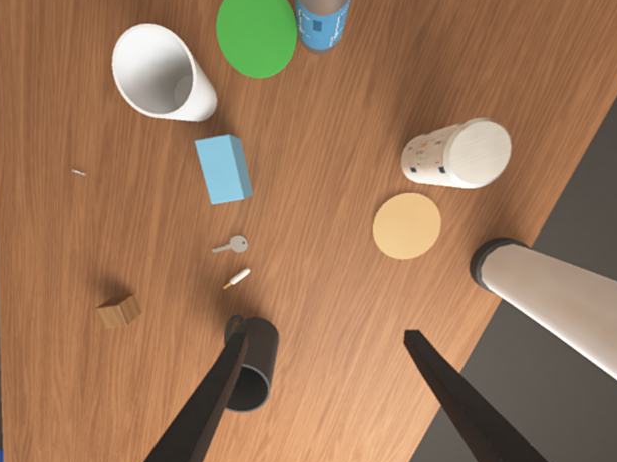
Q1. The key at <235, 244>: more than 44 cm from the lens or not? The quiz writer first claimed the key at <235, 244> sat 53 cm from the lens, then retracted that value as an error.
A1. no

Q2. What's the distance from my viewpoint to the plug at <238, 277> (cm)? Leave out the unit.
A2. 39

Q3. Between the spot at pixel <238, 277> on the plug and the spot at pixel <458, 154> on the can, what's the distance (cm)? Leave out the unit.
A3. 34

